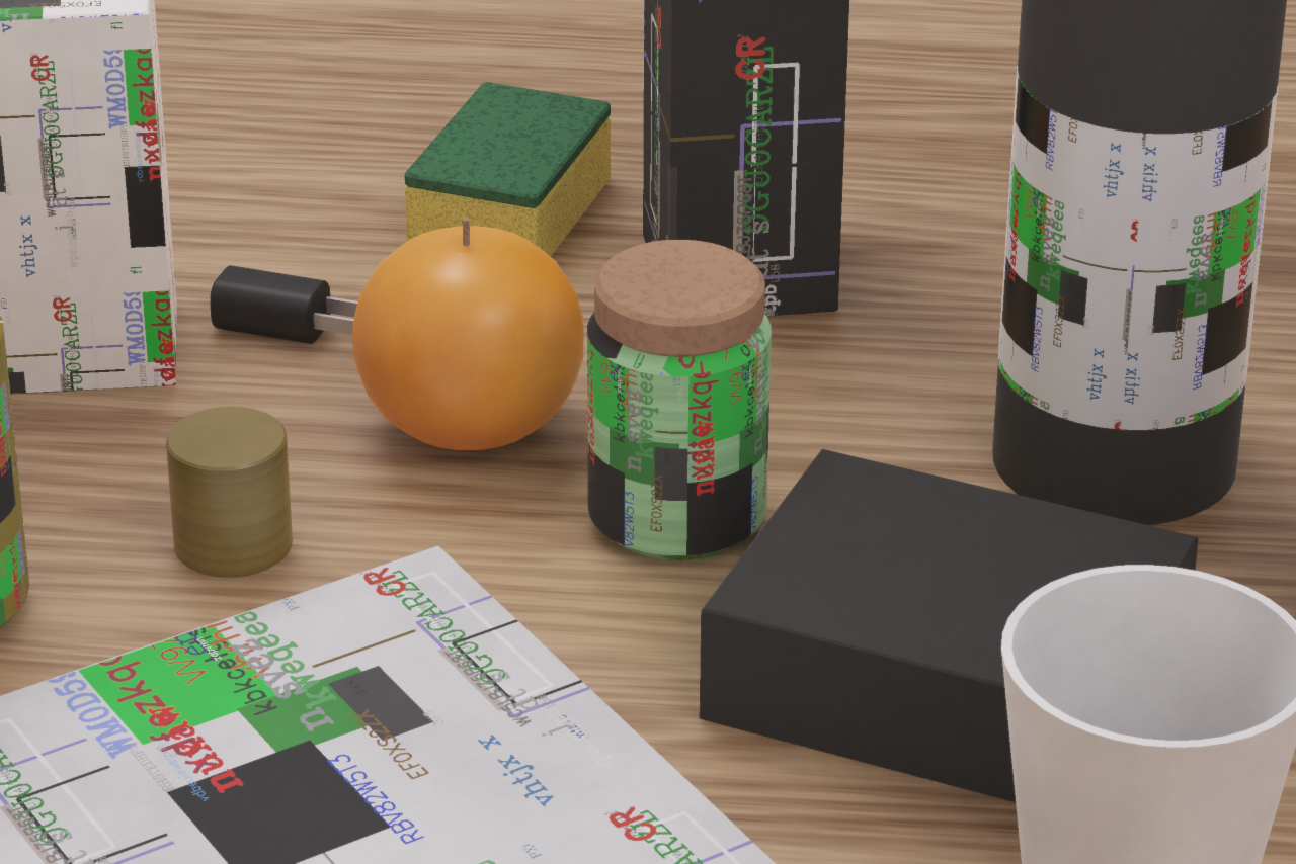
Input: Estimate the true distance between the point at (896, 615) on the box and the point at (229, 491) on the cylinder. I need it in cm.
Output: 23.6 cm
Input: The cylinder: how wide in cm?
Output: 4 cm
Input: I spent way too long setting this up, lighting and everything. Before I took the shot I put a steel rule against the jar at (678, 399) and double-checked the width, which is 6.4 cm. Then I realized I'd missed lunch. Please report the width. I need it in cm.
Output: 6.4 cm
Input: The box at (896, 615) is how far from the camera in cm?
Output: 121 cm
